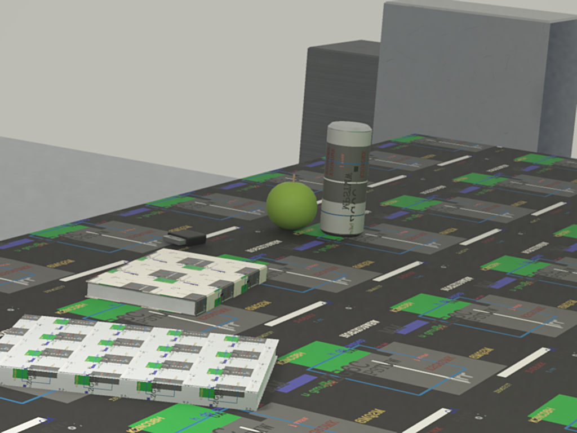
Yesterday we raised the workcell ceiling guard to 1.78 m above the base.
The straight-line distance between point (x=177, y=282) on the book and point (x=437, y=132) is 1.58 m.
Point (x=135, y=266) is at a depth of 1.84 m.
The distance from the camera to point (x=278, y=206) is 2.13 m.
